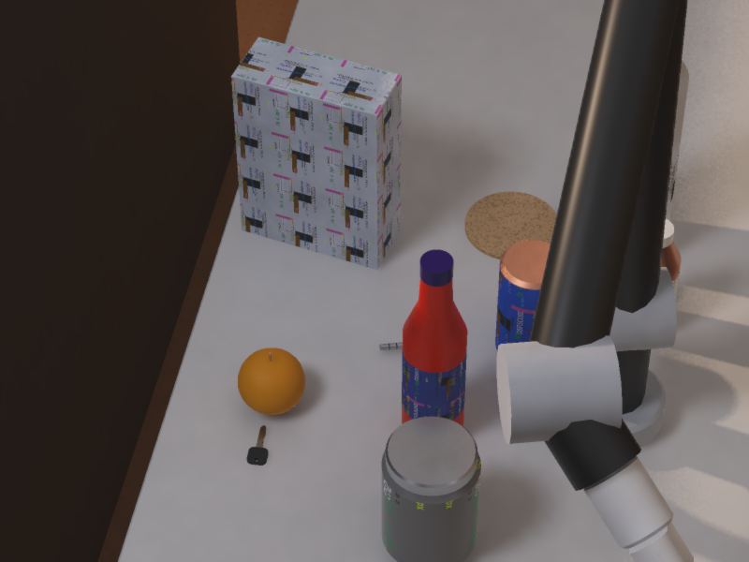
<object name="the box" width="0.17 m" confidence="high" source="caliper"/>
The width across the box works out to 0.17 m.
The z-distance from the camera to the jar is 1.9 m.
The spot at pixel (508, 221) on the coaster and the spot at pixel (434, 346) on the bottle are 0.36 m apart.
